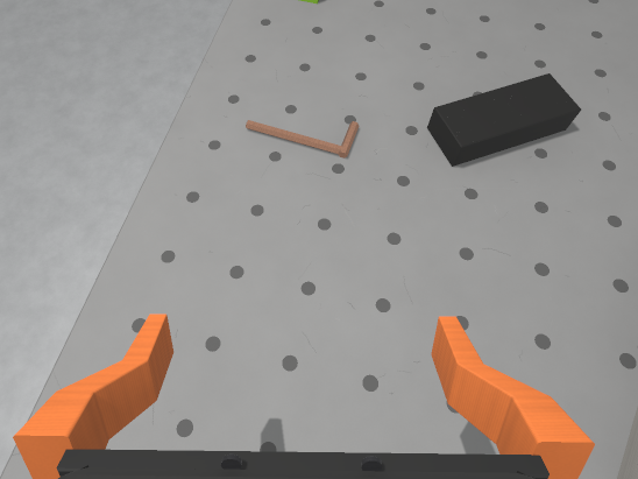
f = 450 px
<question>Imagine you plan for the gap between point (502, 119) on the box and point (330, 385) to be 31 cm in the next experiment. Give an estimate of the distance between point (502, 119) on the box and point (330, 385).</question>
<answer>23 cm</answer>
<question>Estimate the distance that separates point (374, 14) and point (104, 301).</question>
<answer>35.1 cm</answer>
